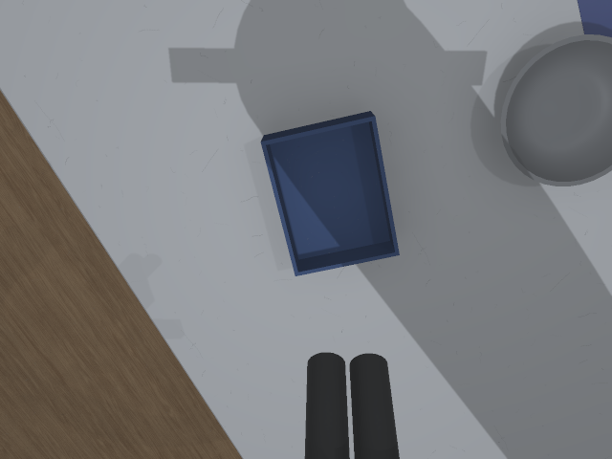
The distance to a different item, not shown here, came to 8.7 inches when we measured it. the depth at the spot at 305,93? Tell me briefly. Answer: Maybe 12.2 inches.
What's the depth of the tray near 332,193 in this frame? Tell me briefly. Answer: Approximately 13 inches.
